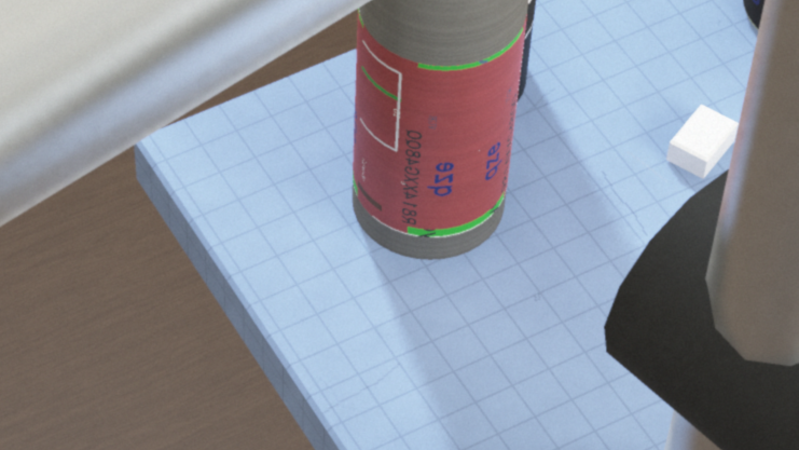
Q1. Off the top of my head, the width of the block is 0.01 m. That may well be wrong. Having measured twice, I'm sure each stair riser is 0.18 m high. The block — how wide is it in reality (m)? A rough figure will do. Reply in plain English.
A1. 0.02 m or so.

